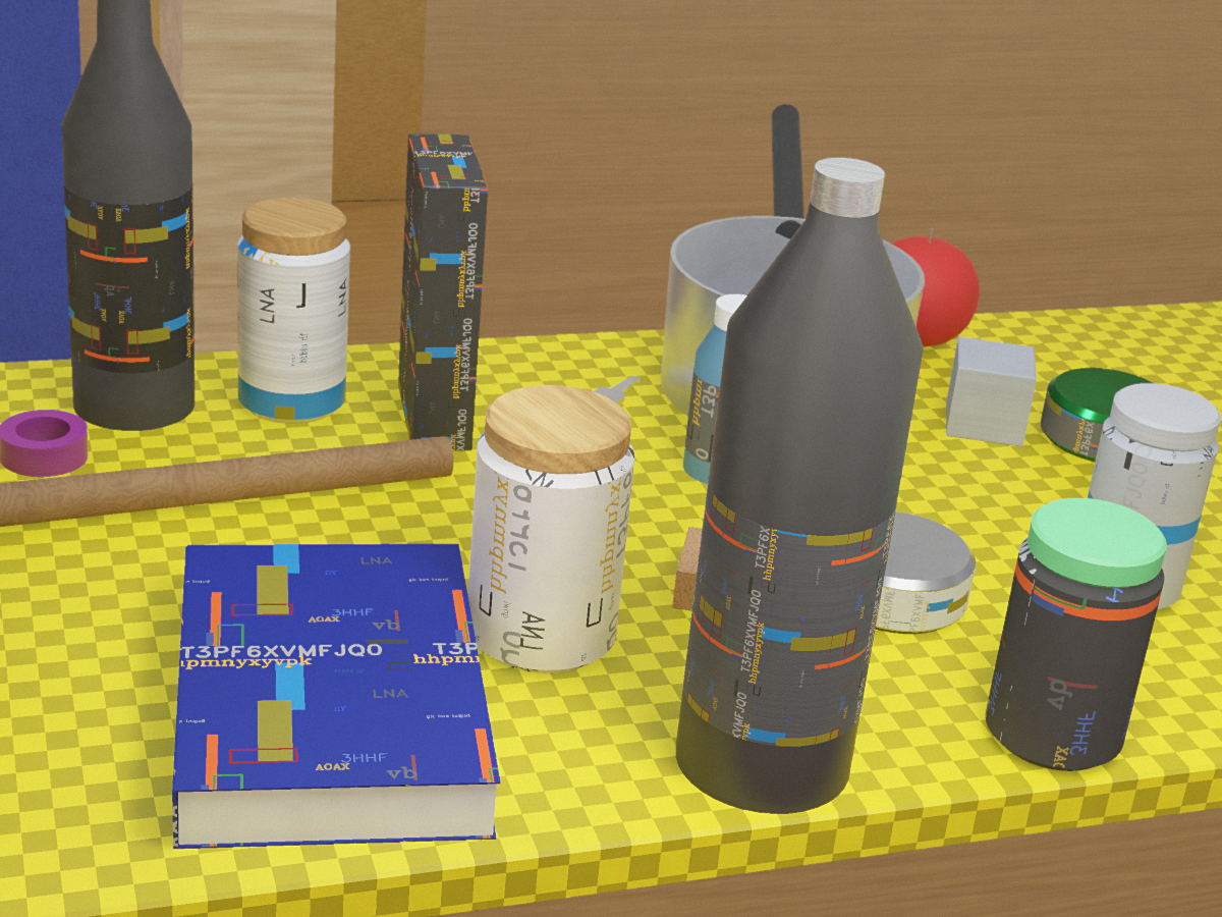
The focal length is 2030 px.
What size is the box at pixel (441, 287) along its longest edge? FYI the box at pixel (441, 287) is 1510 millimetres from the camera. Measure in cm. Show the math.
Distance from the camera ≈ 151.0 cm, as given
Opposite edges: (436, 436), (449, 134)
Apparent span = √((449 - 436)² + (436 - 134)²) = 302 px
Real span = distance from the camera · apparent span / focal length = 151.0 · 302 / 2030 = 22.5 cm
